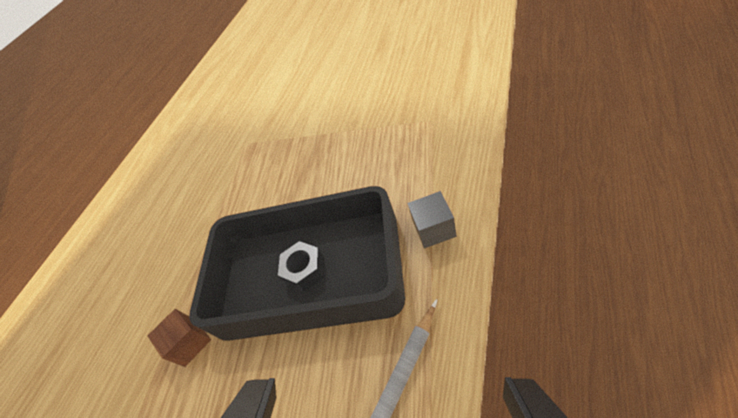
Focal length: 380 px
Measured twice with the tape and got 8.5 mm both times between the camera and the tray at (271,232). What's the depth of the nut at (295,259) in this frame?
Roughly 373 mm.
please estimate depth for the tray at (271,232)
It looks closer to 409 mm, so I'd double-check that 8.5 mm.
